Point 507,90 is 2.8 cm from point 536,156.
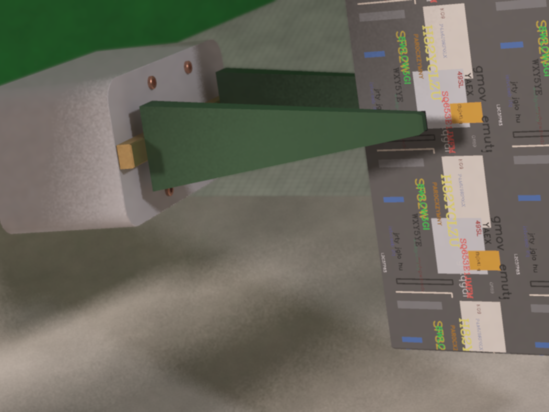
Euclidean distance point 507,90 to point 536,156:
2.8 cm
